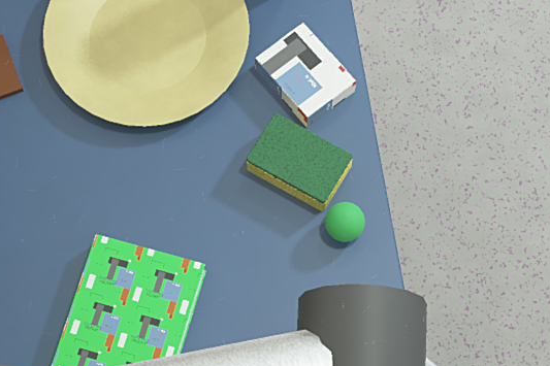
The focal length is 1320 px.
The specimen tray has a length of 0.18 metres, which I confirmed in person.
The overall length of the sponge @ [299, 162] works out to 0.1 metres.
